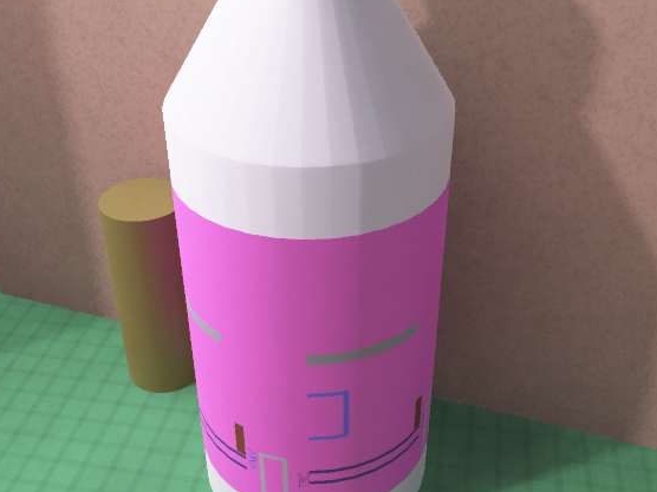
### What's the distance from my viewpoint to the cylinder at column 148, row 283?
Approximately 259mm.

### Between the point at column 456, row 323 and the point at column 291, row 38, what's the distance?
That's roughly 129mm.

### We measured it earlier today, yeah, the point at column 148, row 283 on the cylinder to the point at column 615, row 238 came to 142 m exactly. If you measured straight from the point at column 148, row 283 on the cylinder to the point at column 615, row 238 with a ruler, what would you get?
It looks closer to 142mm, so I'd double-check that 142 m.

